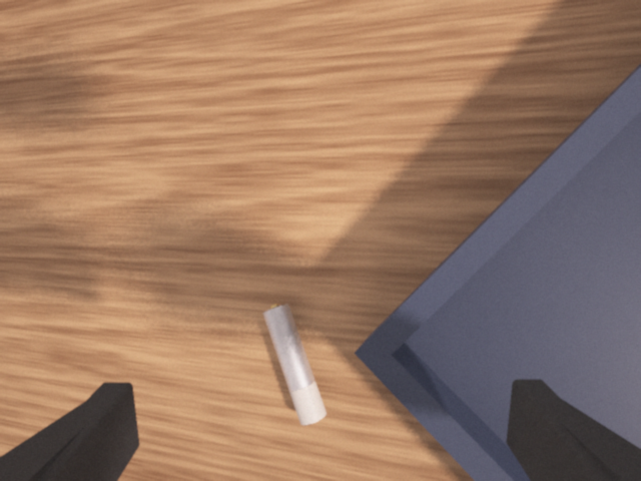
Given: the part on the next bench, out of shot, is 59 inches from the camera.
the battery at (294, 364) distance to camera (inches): 6
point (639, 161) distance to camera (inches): 5
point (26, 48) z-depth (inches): 8
